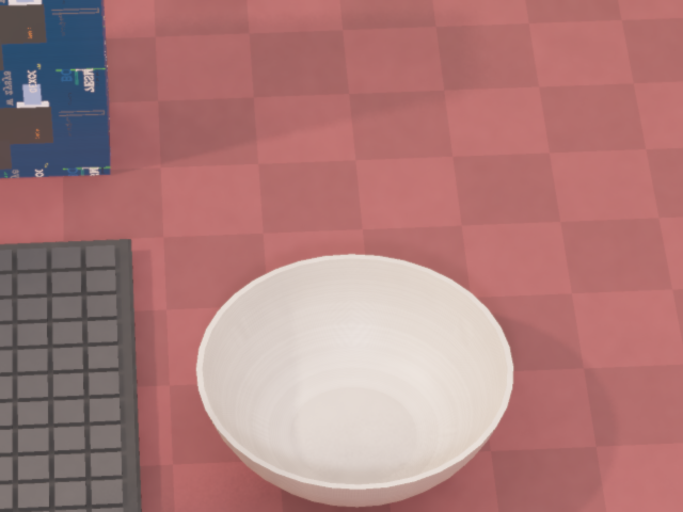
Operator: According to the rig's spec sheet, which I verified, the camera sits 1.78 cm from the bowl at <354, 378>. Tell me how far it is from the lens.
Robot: 1.78 cm can't be right. It looks like about 1.78 m.
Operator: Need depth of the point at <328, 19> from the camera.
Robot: 1.99 m, roughly.
